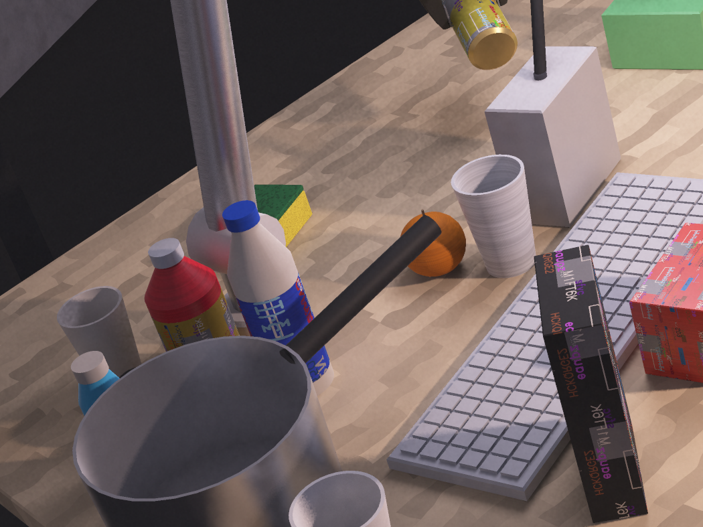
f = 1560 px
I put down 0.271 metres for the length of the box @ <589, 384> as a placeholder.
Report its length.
About 0.203 metres.
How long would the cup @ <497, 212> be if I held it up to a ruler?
Probably 0.114 metres.
